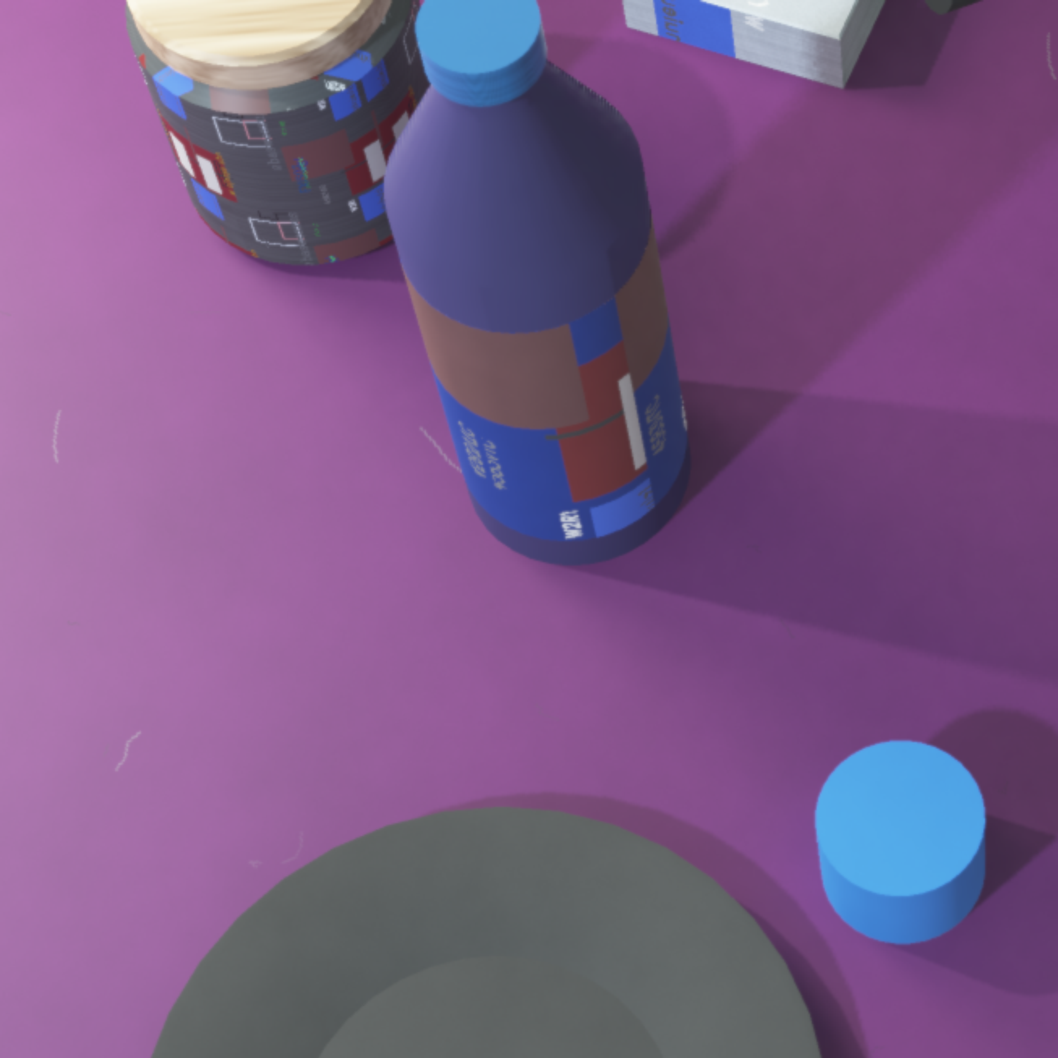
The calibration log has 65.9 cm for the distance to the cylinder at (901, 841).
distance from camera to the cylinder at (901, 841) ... 65.9 cm
